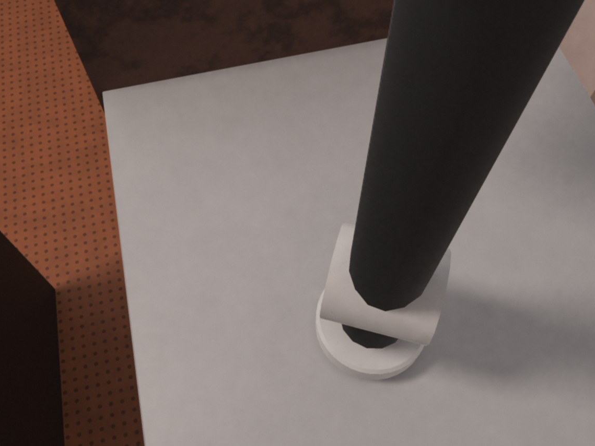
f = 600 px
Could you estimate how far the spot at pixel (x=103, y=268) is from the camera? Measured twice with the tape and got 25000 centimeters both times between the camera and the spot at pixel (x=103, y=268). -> Roughly 150.5 centimeters. The 25000 centimeters figure must have the wrong number or unit.
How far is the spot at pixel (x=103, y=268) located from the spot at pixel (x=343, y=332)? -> 97.2 centimeters
